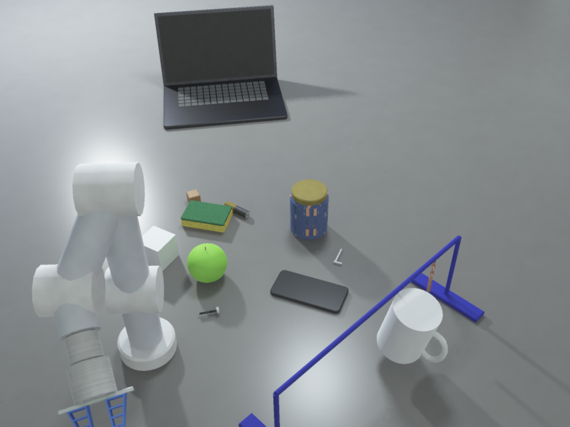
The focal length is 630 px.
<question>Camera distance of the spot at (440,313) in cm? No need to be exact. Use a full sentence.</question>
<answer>The range from the camera to the spot at (440,313) is 107cm.</answer>
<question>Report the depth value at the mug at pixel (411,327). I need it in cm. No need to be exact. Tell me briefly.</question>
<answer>The mug at pixel (411,327) sits 105cm from the camera.</answer>
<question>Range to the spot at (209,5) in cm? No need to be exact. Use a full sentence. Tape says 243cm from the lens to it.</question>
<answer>Along the camera's viewing axis, the spot at (209,5) is 243cm out.</answer>
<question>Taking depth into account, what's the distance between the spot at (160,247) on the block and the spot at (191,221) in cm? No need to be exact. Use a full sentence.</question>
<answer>The vector from the spot at (160,247) on the block to the spot at (191,221) has a length of 14cm.</answer>
